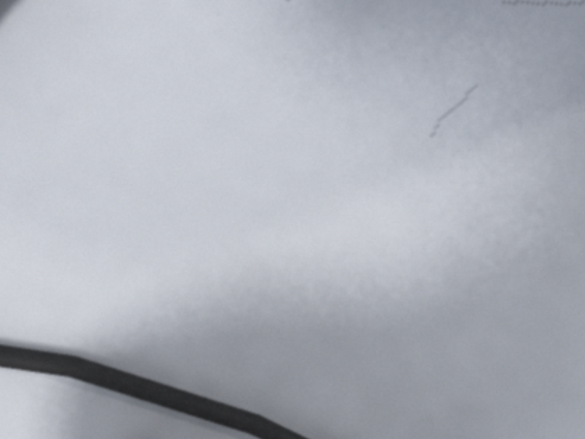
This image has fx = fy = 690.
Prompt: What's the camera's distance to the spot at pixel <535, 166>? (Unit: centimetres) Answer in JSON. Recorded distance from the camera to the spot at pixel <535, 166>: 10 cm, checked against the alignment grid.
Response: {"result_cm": 10}

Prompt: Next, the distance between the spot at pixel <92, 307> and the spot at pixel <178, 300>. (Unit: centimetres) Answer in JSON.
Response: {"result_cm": 1.2}

